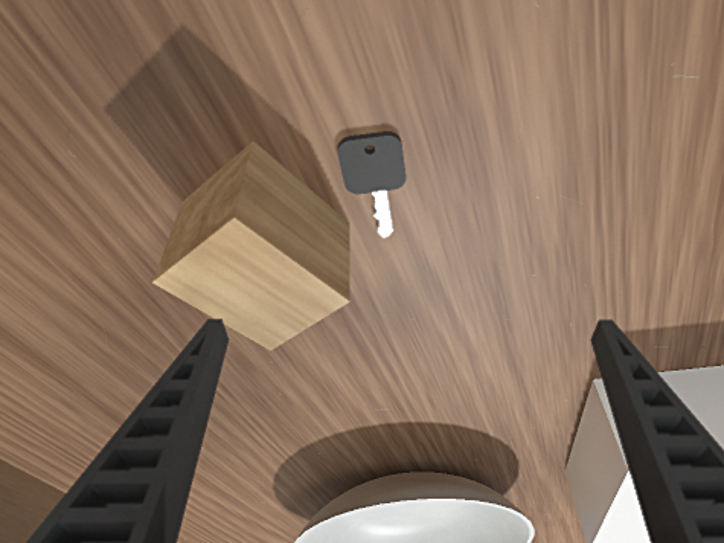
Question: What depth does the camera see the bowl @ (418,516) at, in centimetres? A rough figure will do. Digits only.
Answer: 44

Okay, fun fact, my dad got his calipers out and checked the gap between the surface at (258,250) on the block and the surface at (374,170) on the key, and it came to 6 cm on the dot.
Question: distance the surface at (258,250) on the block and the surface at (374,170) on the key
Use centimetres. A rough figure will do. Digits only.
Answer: 6

